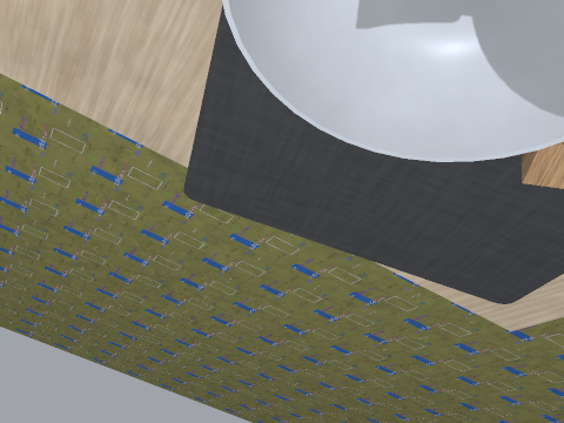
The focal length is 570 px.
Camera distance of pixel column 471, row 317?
234.5 cm.

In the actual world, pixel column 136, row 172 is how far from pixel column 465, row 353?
170.7 cm.

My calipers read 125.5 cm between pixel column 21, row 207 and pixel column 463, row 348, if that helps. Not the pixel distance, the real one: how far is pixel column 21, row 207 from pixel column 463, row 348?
125.5 cm.

